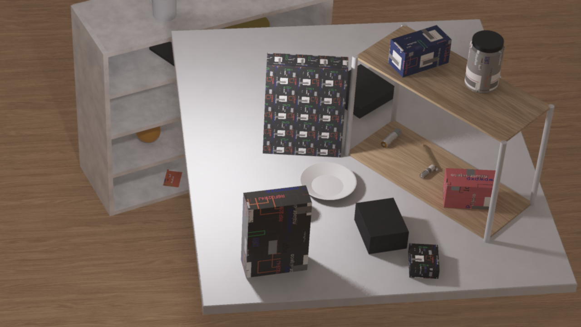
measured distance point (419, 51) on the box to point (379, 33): 0.71 m
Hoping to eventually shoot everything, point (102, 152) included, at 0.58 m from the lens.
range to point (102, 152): 5.1 m
